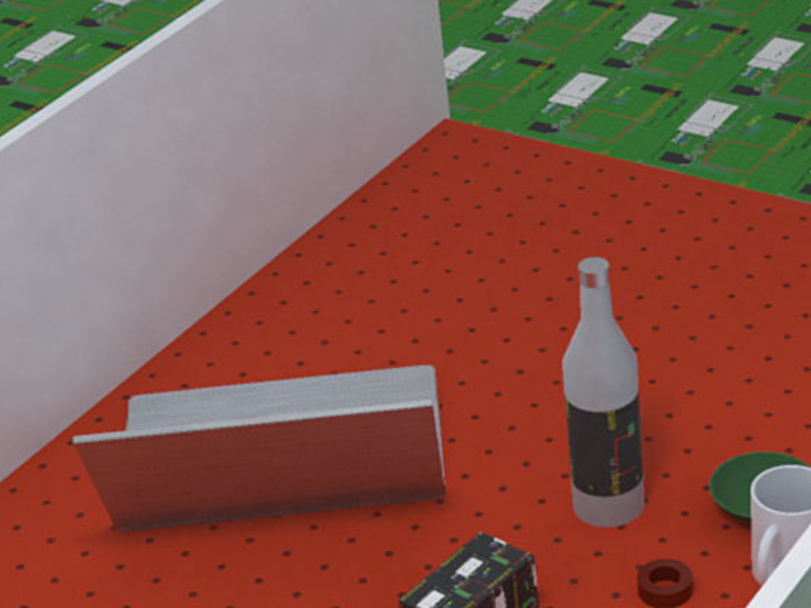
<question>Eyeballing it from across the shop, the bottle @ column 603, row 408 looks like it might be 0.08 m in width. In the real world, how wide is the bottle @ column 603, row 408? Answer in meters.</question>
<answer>About 0.07 m.</answer>
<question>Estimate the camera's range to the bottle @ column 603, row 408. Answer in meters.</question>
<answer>About 2.28 m.</answer>
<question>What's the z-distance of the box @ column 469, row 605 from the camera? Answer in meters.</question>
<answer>About 2.17 m.</answer>
